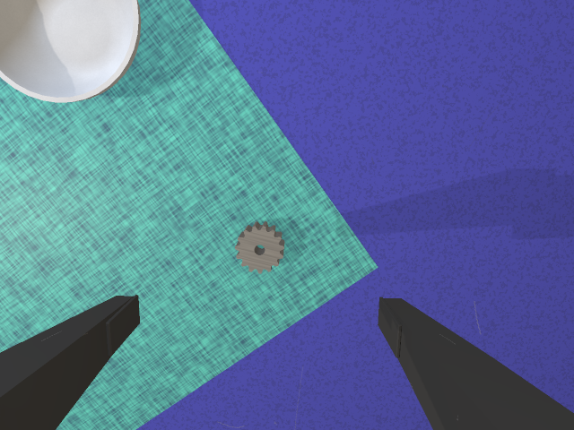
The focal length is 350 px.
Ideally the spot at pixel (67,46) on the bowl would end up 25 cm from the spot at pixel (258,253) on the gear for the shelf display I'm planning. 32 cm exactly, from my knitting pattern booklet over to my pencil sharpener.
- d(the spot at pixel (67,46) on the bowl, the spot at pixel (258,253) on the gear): 19 cm
